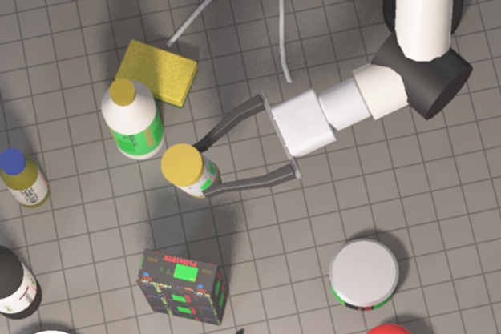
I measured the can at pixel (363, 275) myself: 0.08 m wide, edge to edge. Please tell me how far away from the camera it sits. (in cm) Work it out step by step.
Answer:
Physical span ≈ 8.0 cm (your figure)
Endpoints: (330, 270), (397, 279)
Span in pixels = √((397 - 330)² + (279 - 270)²) = 68 px
Focal length ≈ 1580 px
Depth = focal length × physical span / span in pixels = 1580 × 8.0 / 68 = 185.9 cm
